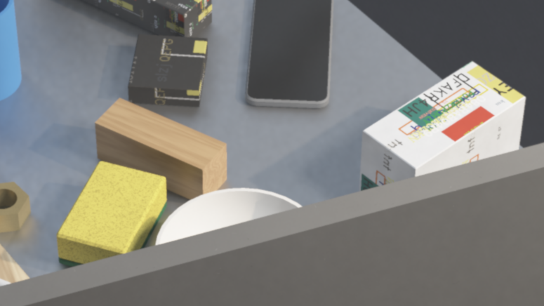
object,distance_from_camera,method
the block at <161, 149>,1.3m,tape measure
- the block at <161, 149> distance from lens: 1.3m
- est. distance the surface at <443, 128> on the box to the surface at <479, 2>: 0.99m
